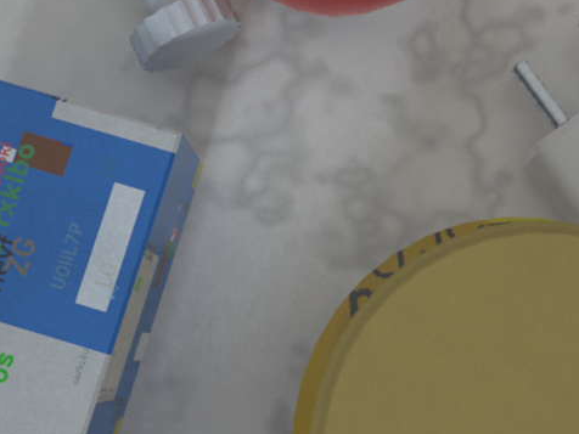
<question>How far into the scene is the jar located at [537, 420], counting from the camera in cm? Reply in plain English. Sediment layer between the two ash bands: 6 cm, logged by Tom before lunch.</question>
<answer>Somewhere near 15 cm.</answer>
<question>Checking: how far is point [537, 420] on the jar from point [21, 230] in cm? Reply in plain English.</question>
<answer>That's roughly 11.7 cm.</answer>
